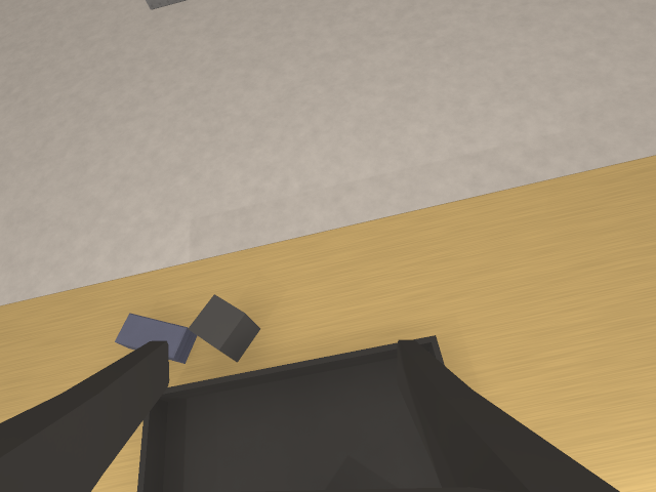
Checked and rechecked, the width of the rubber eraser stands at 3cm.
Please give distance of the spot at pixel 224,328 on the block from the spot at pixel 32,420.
~24.4cm
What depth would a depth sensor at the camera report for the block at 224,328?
~31.9cm
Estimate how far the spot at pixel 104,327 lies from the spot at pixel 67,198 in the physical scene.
~170.5cm
